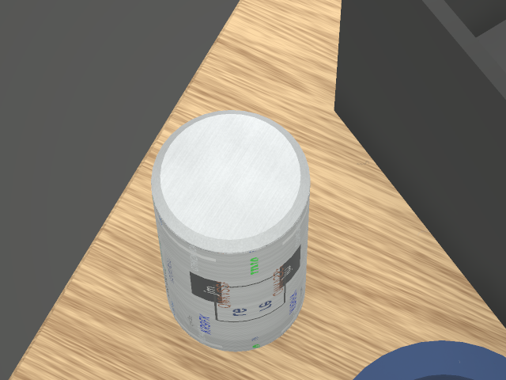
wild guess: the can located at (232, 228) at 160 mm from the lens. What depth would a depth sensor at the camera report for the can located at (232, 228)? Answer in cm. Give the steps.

Actual size ≈ 6.4 cm
Opposite edges: (157, 230), (307, 230)
Size in the image = 307 - 157 = 150 px
Focal length ≈ 1680 px
Depth = focal length * actual size / size in the image = 1680 * 6.4 / 150 = 71.7 cm
